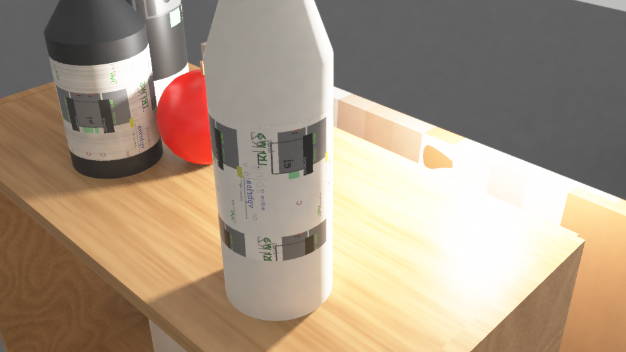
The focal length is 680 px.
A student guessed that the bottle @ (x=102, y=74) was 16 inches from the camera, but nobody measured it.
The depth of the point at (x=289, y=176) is 12.5 inches.
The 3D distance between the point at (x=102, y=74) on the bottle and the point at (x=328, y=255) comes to 7.8 inches.
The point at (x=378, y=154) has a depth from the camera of 20.1 inches.
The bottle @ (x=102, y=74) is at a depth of 17.5 inches.
